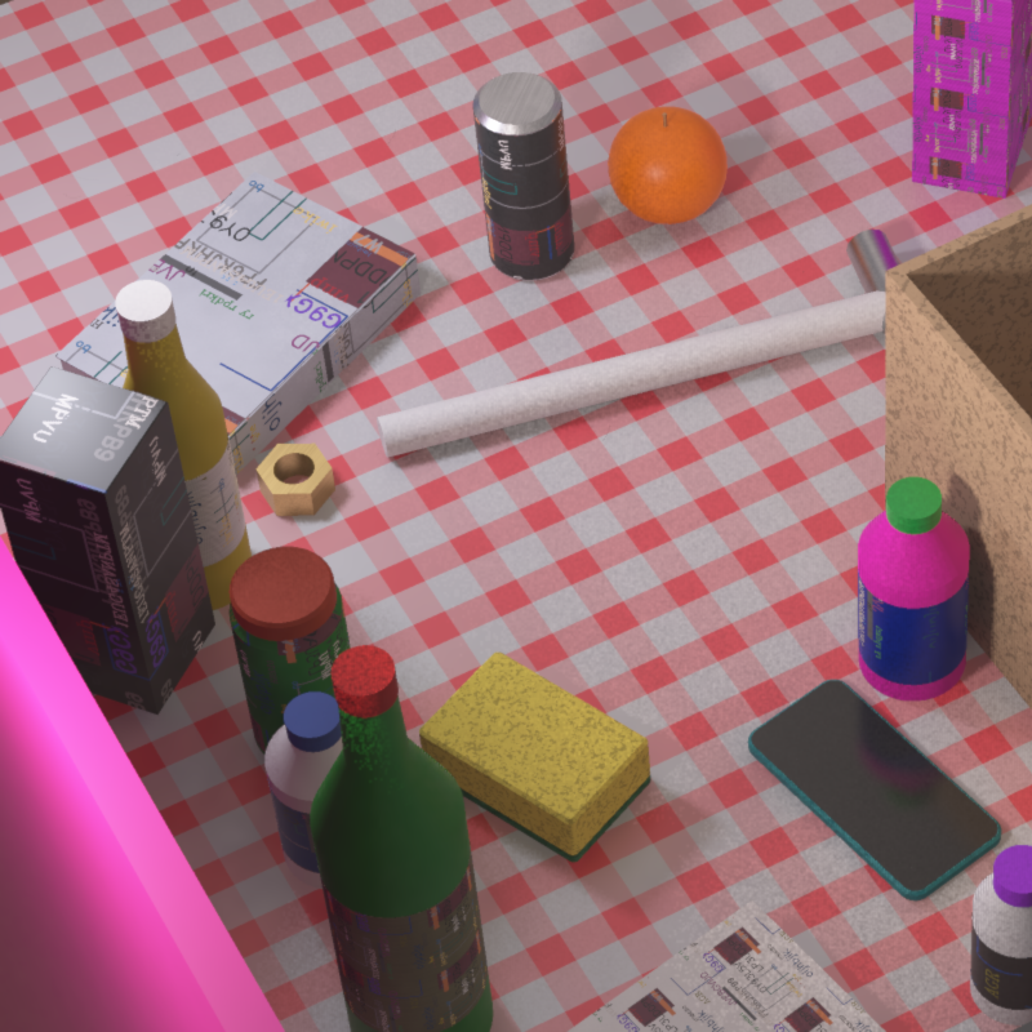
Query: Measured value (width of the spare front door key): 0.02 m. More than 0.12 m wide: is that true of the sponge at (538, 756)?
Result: no
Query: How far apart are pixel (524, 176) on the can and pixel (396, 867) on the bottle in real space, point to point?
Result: 0.57 m
